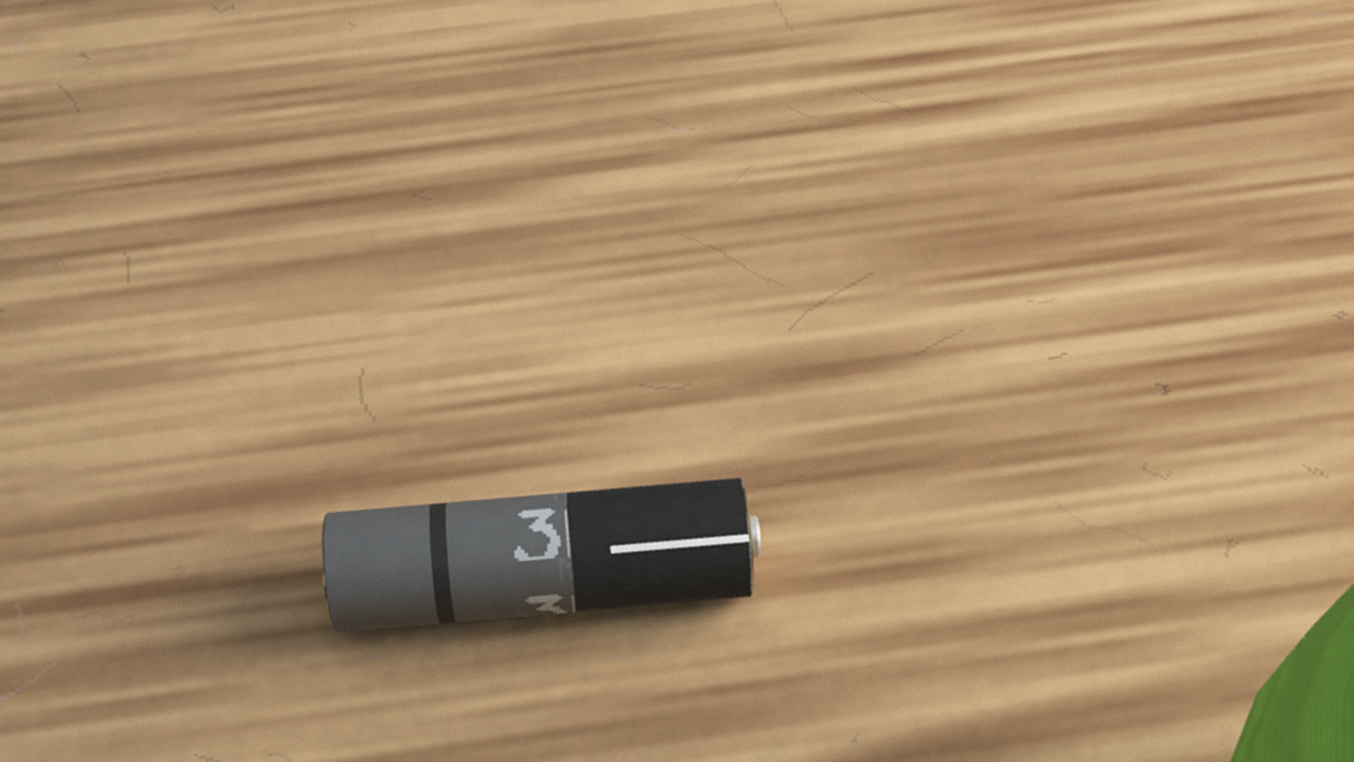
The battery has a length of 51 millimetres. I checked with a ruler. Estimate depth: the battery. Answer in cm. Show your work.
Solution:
True span ≈ 5.1 cm (from the question)
Endpoints: (323, 573), (759, 536)
Span in the image = √((759 - 323)² + (573 - 536)²) = 438 px
Focal length ≈ 2350 px
Depth = focal length · true span / span in the image = 2350 · 5.1 / 438 = 27.4 cm
